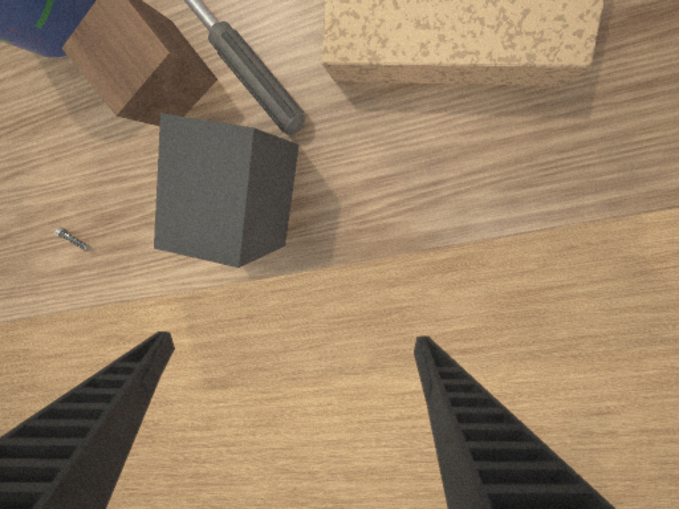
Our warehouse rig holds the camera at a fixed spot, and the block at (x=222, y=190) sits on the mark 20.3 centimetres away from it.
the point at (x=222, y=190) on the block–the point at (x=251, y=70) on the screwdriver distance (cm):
10.2
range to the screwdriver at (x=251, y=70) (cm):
24.6
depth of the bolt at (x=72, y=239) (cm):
32.1
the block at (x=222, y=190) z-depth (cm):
20.3
